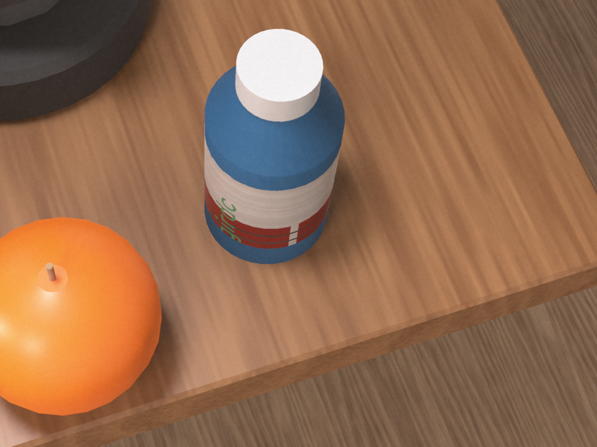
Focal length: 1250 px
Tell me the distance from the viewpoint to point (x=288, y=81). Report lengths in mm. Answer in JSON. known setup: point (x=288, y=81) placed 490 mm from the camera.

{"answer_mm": 490}

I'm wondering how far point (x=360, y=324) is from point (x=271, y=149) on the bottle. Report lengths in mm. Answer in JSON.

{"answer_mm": 113}

